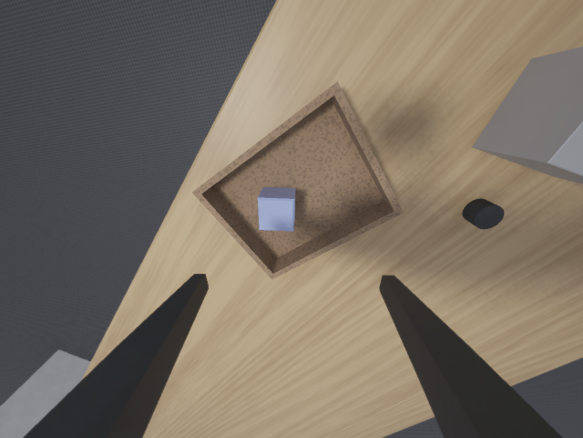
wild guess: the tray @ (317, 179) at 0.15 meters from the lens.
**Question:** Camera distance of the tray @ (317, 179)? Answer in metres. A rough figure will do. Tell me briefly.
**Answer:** 0.18 meters or so.

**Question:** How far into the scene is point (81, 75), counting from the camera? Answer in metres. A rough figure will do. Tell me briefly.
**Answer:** Roughly 0.85 meters.

